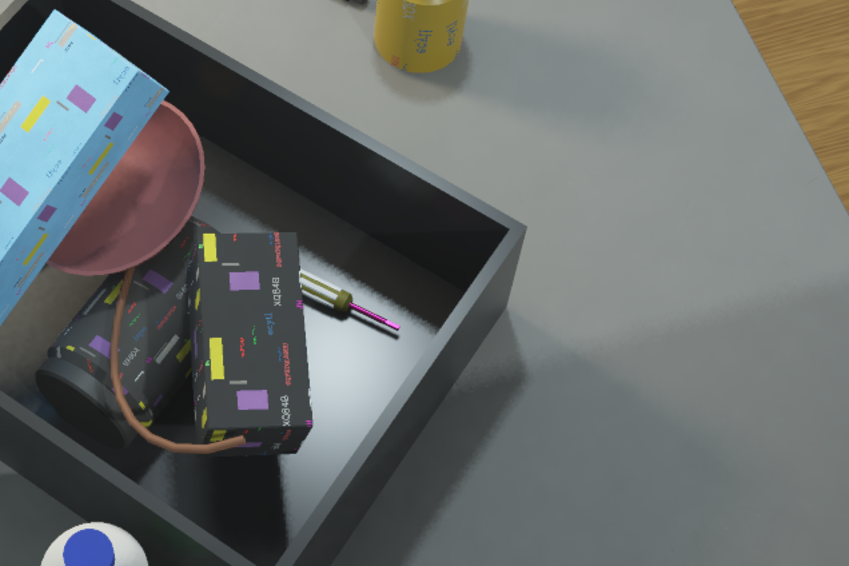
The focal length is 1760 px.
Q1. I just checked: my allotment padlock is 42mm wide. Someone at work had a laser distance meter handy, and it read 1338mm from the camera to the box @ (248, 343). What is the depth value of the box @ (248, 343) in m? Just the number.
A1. 1.338

